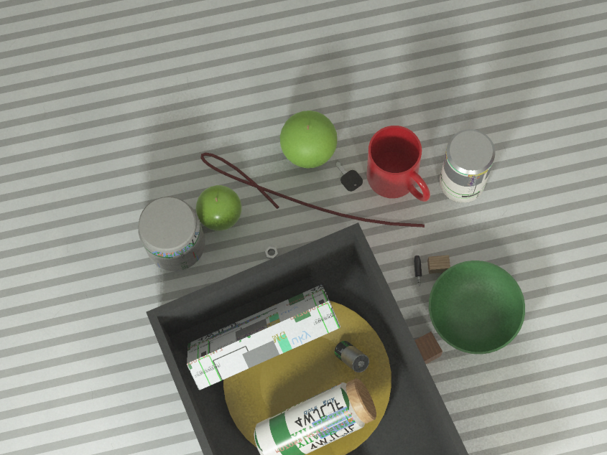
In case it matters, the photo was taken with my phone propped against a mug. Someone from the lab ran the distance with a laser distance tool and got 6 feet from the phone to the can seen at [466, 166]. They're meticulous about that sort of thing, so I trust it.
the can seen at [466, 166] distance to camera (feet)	6
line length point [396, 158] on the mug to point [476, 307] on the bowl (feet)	0.9
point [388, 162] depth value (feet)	6.5
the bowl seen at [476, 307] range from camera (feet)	6.2
